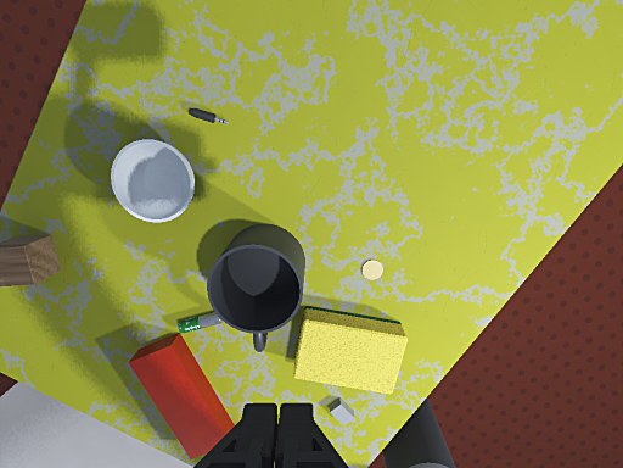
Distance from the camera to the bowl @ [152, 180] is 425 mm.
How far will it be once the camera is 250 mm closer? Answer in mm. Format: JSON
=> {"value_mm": 175}
